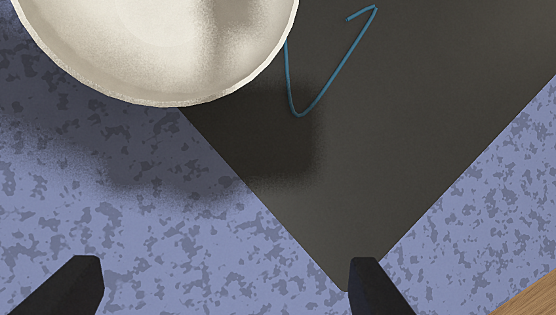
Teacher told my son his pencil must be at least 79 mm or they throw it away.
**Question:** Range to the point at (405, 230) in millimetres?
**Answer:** The point at (405, 230) has a depth from the camera of 340 mm.

